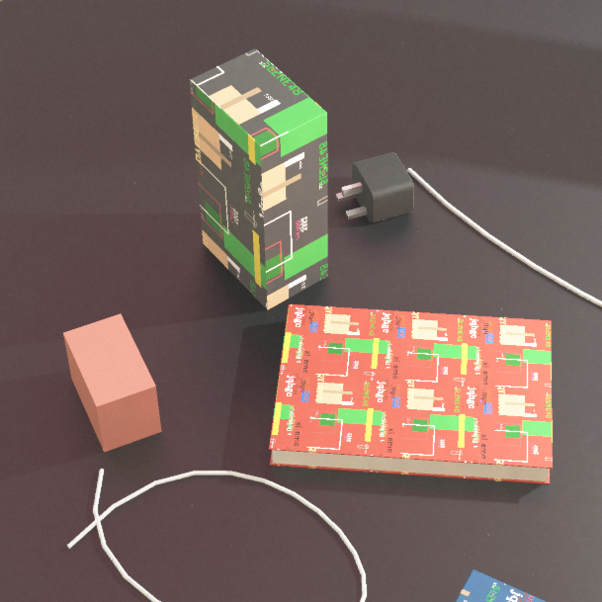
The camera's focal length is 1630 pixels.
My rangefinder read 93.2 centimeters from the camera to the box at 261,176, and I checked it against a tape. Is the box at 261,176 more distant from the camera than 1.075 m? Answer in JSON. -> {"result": false}
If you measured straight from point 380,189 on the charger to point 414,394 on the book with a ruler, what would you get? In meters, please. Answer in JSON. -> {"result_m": 0.159}
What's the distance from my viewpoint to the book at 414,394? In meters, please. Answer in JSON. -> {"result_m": 0.954}
